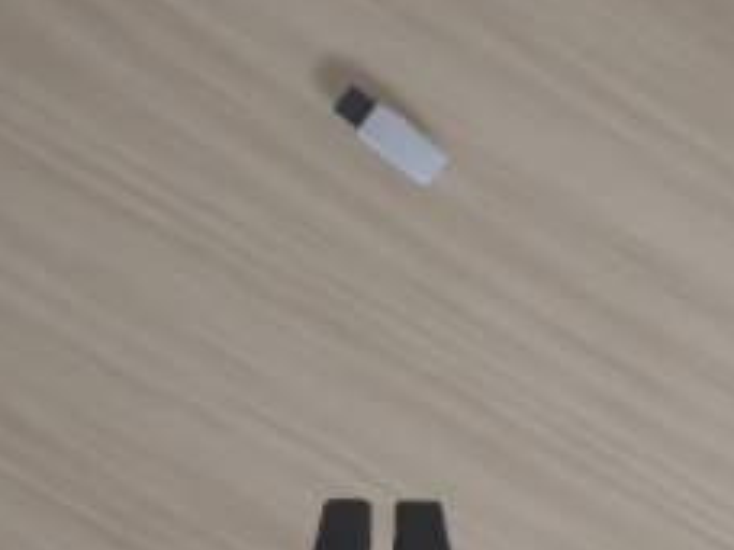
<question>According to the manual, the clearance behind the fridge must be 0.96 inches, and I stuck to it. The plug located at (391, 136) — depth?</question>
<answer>17.5 inches</answer>
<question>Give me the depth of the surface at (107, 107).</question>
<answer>18.1 inches</answer>
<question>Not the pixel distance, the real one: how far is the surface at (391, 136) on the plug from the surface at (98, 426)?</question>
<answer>6.4 inches</answer>
